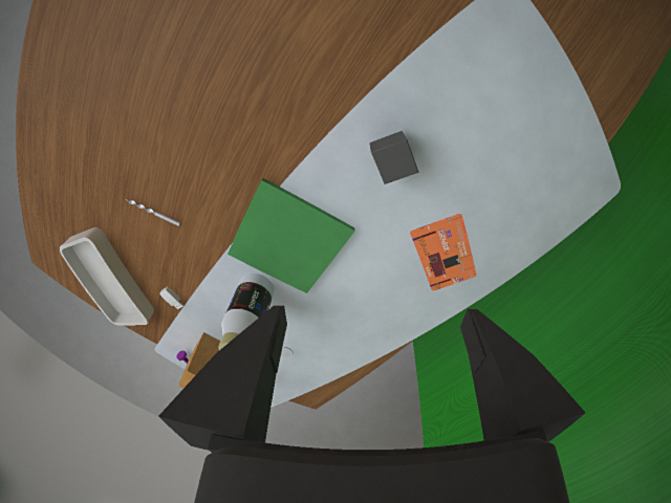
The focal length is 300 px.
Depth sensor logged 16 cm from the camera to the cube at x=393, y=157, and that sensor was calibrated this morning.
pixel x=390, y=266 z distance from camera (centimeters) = 23
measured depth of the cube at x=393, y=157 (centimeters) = 16
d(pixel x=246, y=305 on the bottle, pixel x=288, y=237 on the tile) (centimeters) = 6
